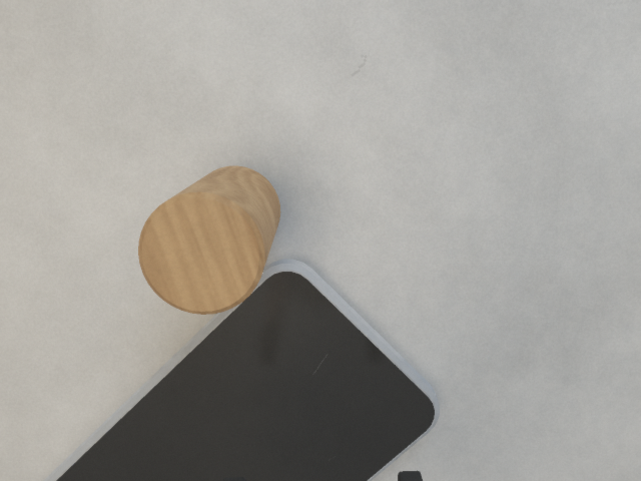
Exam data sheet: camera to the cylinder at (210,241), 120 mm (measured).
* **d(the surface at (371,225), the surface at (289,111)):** 42 mm
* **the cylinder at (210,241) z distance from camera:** 120 mm
